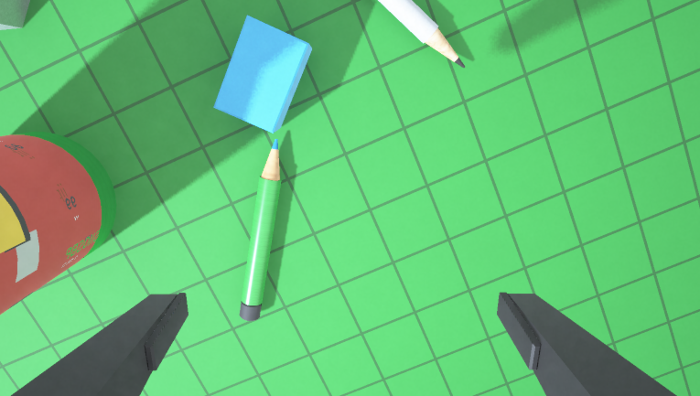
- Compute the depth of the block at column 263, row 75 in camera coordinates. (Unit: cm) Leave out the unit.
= 18.6
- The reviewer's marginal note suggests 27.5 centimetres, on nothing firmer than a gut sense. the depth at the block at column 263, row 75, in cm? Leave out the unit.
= 18.6
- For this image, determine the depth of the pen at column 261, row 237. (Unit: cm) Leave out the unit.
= 22
